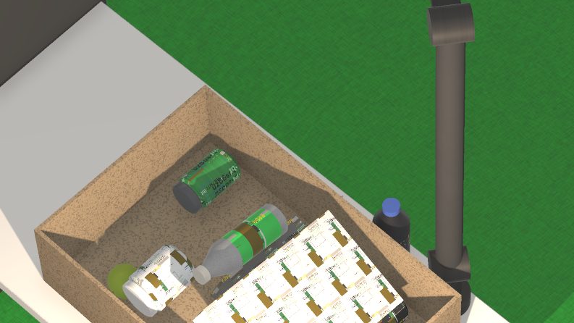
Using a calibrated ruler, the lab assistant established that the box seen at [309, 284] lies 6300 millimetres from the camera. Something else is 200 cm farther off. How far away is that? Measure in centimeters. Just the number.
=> 830
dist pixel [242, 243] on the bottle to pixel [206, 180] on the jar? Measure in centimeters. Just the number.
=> 29
